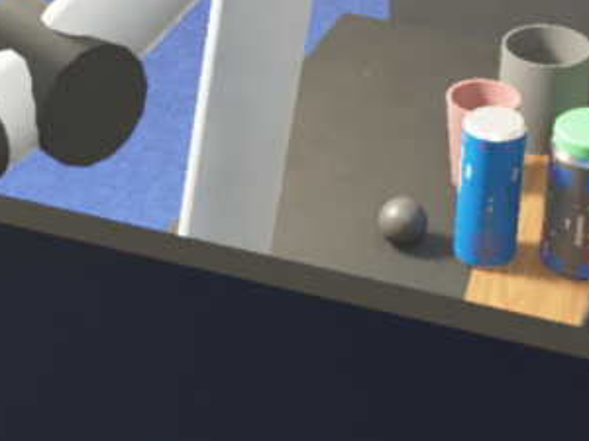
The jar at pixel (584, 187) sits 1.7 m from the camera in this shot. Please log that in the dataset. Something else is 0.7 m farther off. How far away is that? 2.4 m.
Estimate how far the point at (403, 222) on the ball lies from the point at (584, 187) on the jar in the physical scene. Roughly 0.17 m.
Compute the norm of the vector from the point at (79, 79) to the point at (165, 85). Roughly 2.08 m.
